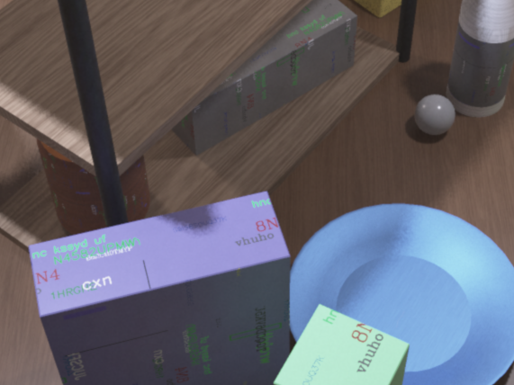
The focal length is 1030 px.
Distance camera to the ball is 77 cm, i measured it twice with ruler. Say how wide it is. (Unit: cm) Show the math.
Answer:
Depth = 77.0 cm (as stated)
Edges: (415, 117), (454, 111)
Span in the image = √((454 - 415)² + (117 - 111)²) = 39 px
Actual span = depth · span in the image / focal length = 77.0 · 39 / 1030 = 2.9 cm
